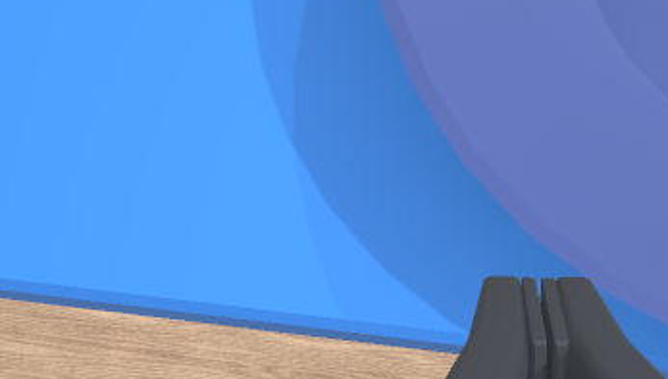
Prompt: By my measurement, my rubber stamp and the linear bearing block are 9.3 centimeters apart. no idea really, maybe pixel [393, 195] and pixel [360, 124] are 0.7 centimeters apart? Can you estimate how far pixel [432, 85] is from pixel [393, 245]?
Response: 3.5 centimeters

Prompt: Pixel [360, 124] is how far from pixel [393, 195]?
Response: 1.5 centimeters

